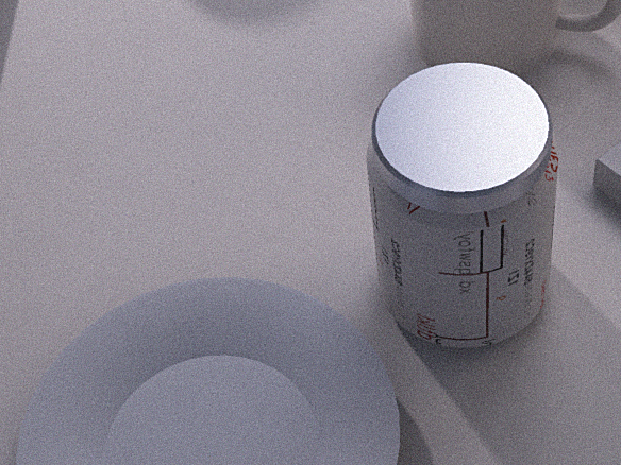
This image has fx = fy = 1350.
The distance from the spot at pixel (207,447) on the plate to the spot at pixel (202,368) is 4.4 cm.
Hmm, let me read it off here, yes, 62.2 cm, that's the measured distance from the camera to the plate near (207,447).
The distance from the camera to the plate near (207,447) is 62.2 cm.
